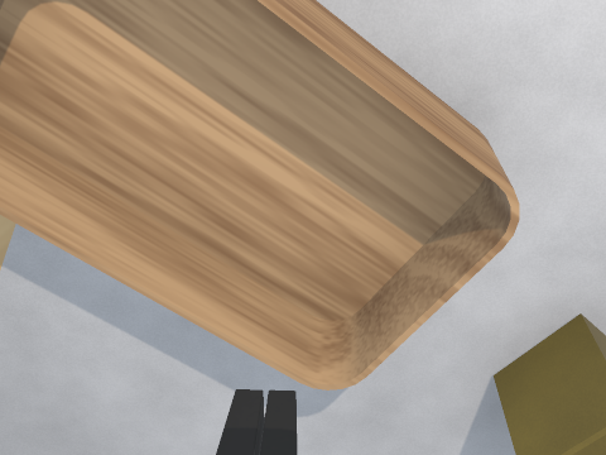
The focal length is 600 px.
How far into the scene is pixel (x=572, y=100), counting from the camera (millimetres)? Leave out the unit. 190
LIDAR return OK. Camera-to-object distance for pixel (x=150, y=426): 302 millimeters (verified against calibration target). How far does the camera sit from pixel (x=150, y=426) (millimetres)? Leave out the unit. 302
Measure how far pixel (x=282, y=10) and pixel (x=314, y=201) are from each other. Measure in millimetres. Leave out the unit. 86
